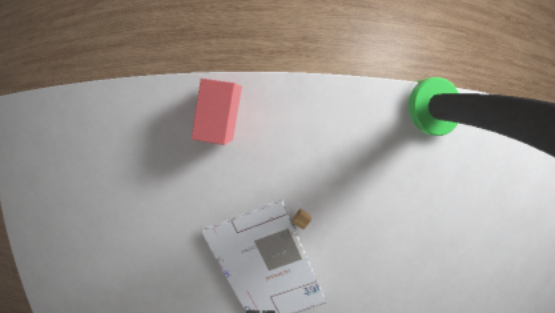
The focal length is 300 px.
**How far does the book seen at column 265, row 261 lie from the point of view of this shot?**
approximately 46.1 centimeters

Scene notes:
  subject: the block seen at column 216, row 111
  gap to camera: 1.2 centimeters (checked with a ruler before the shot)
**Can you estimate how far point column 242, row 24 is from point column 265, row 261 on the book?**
approximately 91.6 centimeters

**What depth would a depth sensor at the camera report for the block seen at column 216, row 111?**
About 37.4 centimeters, going by the photo. Is 1.2 centimeters a typo?

